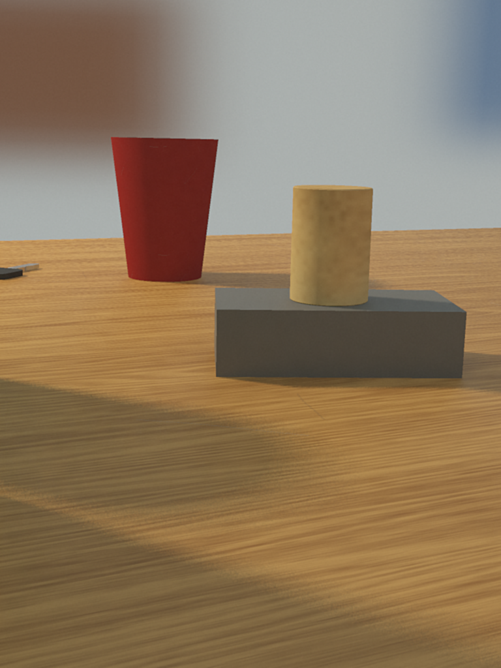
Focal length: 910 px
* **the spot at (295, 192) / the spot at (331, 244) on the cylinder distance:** 2.5 cm
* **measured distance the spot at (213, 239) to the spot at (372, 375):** 46.1 cm
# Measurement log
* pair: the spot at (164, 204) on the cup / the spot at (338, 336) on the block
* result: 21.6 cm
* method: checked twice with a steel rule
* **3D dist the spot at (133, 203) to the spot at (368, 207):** 21.9 cm
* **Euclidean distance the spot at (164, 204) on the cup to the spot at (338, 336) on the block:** 21.6 cm
